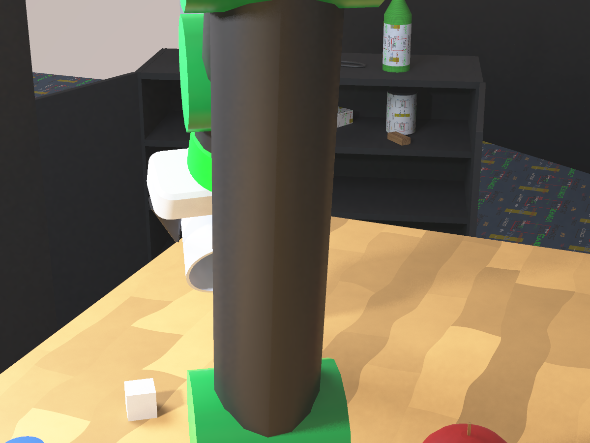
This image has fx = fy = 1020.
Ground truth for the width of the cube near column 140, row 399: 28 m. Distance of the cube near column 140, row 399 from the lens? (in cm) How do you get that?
28 m can't be right, so I'll go by the picture.
True size ≈ 2.8 cm
Endpoints: (125, 401), (156, 397)
Size in the image = √((156 − 125)² + (401 − 397)²) = 31 px
Distance from the camera = focal length × true size ÷ size in the image = 1020 × 2.8 ÷ 31 = 92.1 cm
